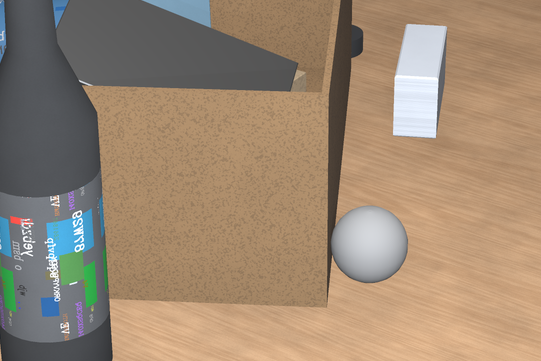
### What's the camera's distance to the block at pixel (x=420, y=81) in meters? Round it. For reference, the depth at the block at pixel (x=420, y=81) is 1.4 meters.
1.4

